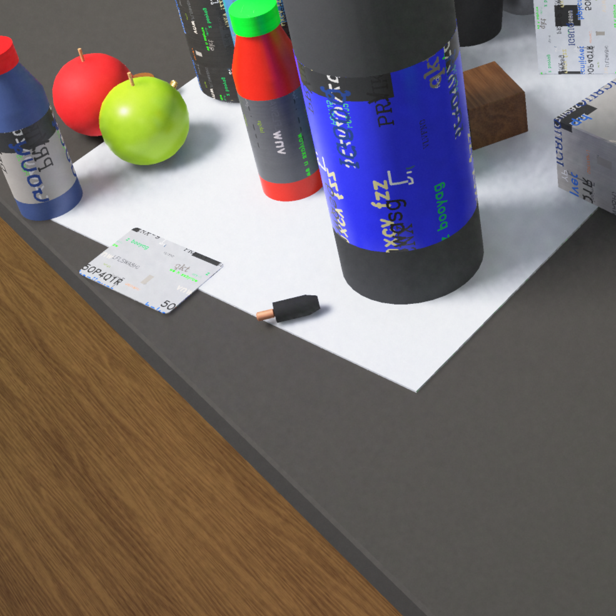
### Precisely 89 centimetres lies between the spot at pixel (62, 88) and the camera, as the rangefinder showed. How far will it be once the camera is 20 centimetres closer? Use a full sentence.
Going by the figure you gave, it's 69 centimetres.

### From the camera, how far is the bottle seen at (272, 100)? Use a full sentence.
The depth of the bottle seen at (272, 100) is 76.3 centimetres.

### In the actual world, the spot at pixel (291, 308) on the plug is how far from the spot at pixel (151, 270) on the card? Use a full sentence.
Measured point to point, the spot at pixel (291, 308) on the plug and the spot at pixel (151, 270) on the card are 11.7 centimetres apart.

